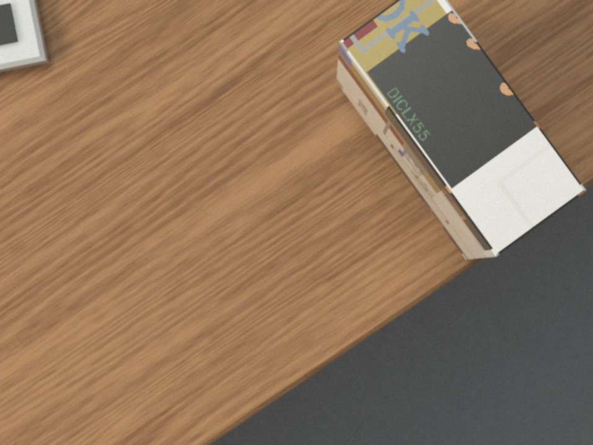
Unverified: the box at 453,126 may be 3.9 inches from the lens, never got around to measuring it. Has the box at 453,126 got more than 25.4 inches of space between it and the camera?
Yes.
